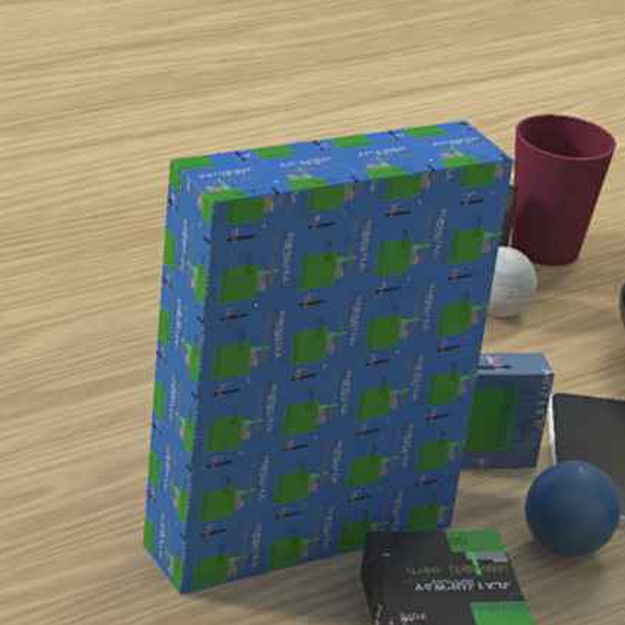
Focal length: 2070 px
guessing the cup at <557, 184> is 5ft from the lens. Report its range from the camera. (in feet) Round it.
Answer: The cup at <557, 184> is at a depth of 6ft.
